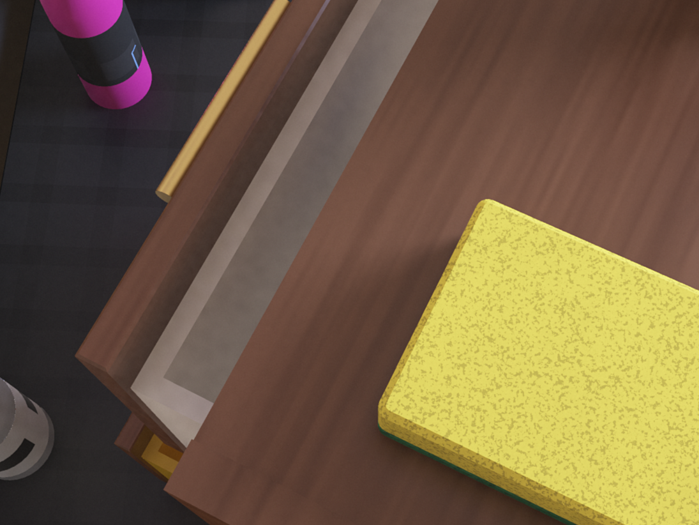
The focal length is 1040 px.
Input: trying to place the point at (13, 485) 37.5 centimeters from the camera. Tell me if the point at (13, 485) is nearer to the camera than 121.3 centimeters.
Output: yes
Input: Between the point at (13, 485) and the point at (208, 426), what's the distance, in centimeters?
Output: 57.7 centimeters
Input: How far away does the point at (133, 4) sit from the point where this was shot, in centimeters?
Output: 96.5 centimeters
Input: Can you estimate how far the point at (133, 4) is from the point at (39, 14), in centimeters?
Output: 8.7 centimeters
